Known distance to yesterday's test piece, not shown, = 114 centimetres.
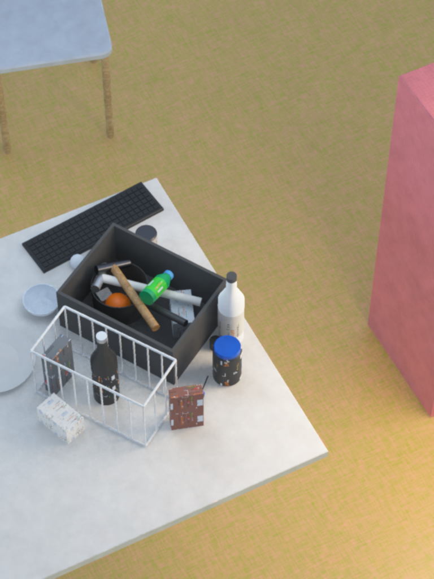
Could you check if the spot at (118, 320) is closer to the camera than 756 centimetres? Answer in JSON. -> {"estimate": true}
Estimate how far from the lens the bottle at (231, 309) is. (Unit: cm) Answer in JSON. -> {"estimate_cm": 510}
